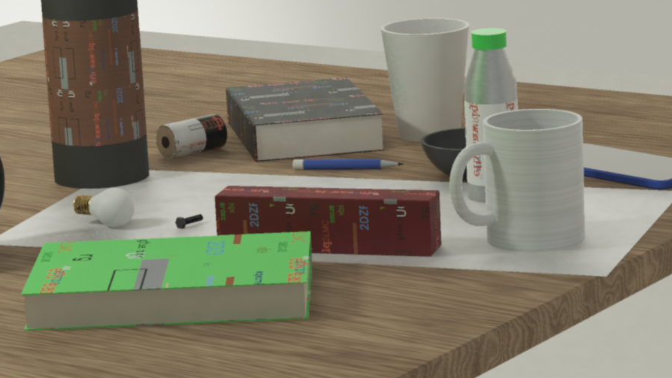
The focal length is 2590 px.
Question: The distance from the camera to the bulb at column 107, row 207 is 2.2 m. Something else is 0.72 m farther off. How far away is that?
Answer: 2.92 m

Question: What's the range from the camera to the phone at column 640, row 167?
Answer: 2.3 m

